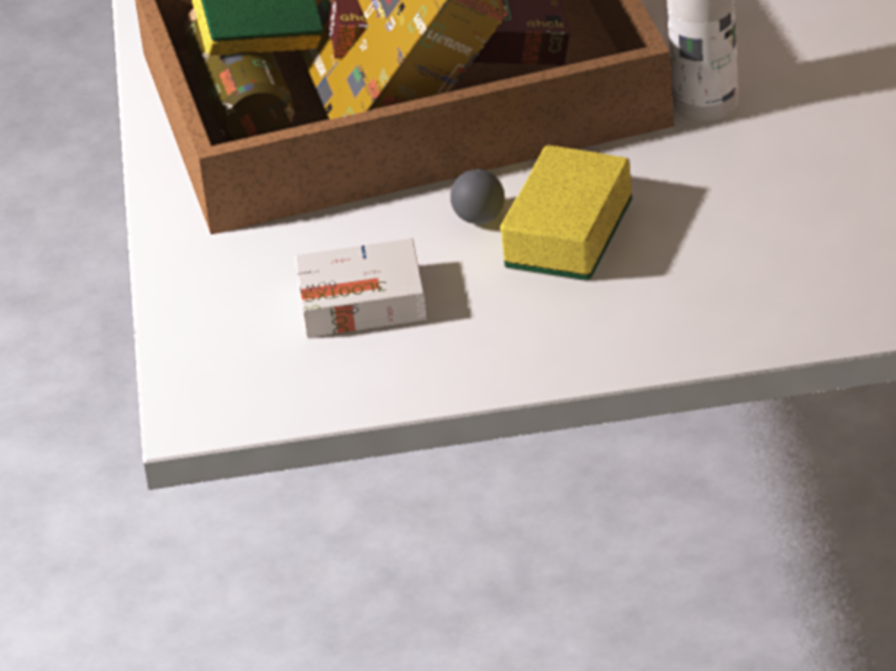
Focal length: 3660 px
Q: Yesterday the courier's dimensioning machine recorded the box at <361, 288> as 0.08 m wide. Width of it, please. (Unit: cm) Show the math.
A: True size = 8.0 cm, as given
Answer: 8.0 cm
